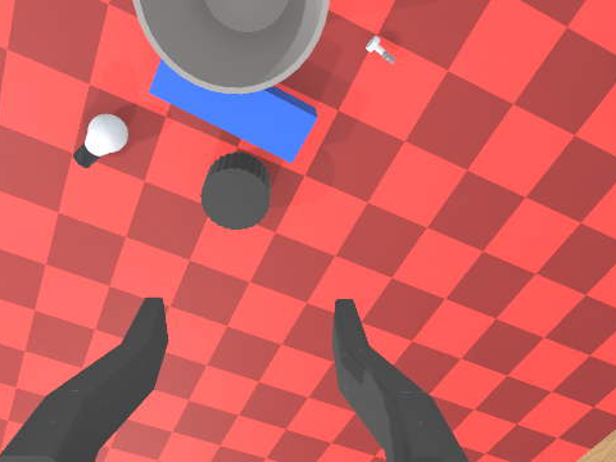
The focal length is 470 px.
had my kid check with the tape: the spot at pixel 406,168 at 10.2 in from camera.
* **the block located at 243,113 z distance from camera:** 8.8 in.
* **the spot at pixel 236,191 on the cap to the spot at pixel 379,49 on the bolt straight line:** 3.8 in.
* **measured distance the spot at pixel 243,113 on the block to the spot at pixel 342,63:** 2.1 in.
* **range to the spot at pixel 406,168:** 10.2 in.
